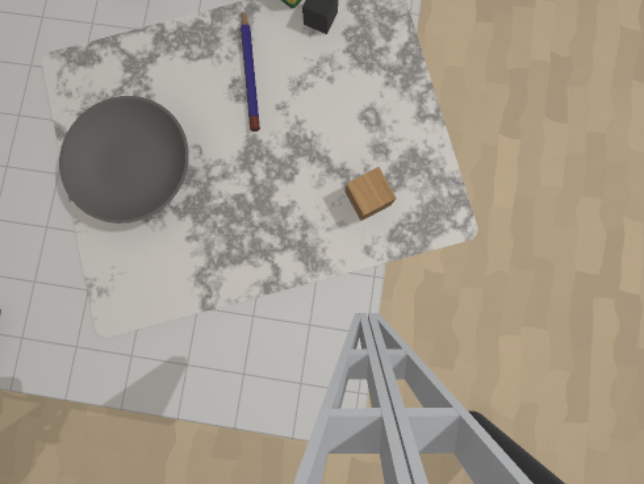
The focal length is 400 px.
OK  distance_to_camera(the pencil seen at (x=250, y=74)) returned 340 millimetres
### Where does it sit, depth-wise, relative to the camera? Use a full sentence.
The pencil seen at (x=250, y=74) has a depth from the camera of 340 millimetres.

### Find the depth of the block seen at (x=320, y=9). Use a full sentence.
The camera sees the block seen at (x=320, y=9) at a depth of 330 millimetres.

